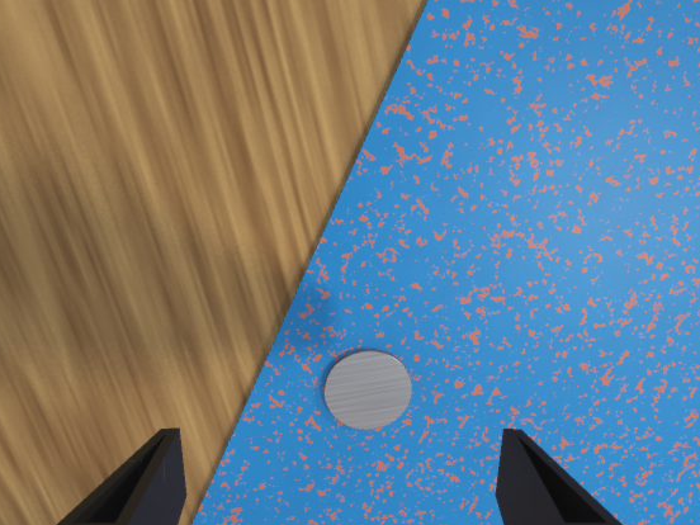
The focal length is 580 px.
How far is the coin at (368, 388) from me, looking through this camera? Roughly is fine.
~16 centimeters
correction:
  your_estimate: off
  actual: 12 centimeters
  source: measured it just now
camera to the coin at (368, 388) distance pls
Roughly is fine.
12 centimeters
